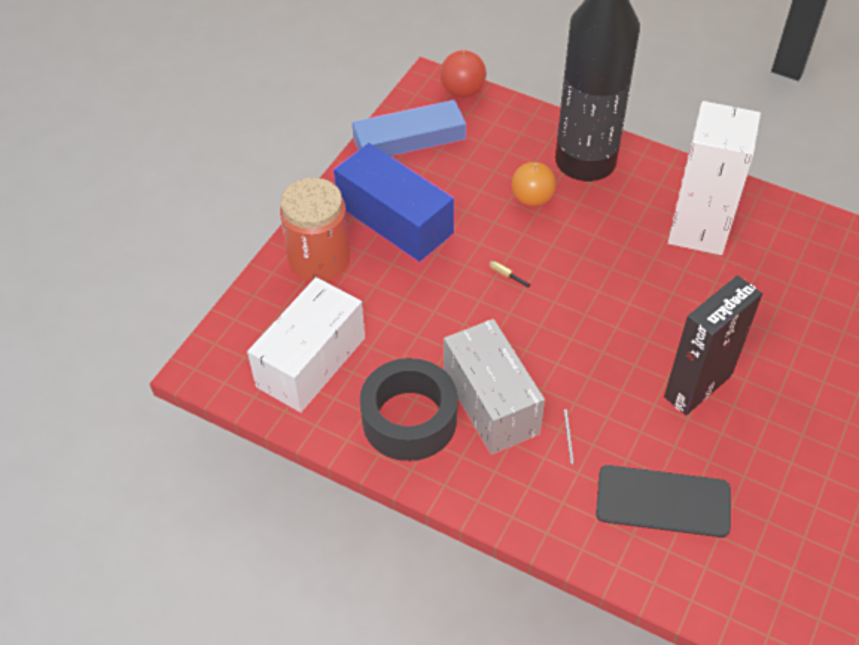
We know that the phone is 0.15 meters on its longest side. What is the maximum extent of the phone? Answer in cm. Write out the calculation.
Actual size ≈ 15.0 cm (given)
So the length is 15.0 cm.
